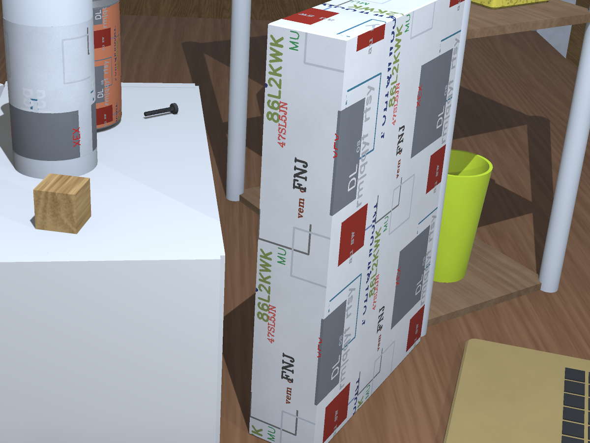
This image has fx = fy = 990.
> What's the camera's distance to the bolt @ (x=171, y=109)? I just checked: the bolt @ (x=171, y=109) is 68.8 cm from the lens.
68.8 cm
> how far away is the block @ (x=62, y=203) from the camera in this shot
51.3 cm
